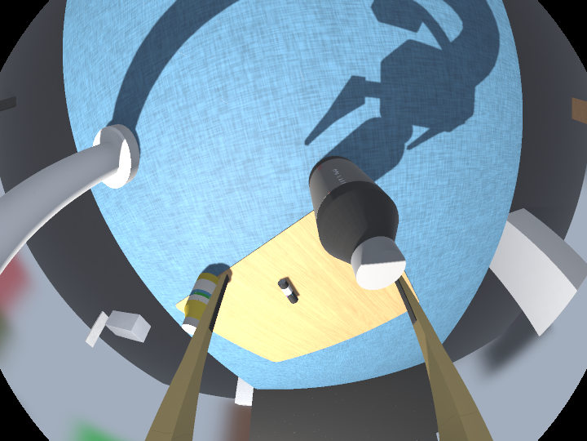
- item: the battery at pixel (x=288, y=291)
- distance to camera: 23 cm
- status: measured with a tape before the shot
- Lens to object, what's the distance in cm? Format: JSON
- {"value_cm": 23}
